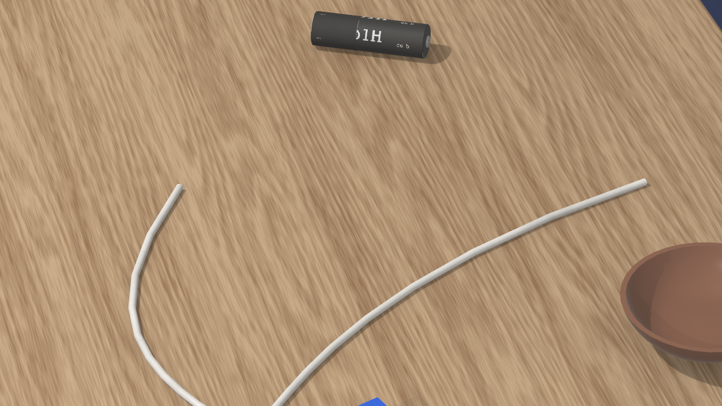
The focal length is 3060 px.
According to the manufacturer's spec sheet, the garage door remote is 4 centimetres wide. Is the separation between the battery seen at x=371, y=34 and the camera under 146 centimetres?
No
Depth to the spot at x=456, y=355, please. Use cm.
162
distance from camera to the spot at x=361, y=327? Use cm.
164
